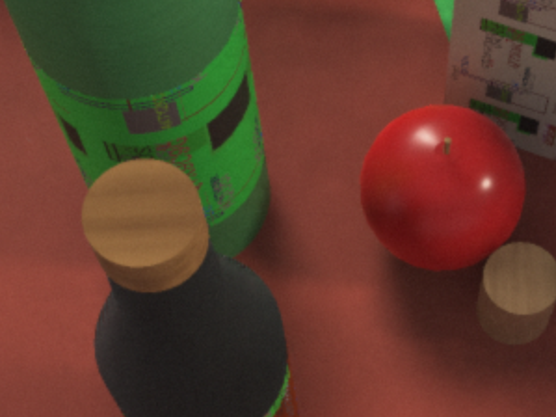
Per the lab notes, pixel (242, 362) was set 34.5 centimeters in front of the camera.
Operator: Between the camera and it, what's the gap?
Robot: It's 34.5 centimeters away.
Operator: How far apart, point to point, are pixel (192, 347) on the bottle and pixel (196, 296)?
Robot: 2.3 centimeters
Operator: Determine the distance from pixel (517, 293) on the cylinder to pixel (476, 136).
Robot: It comes to 5.7 centimeters.
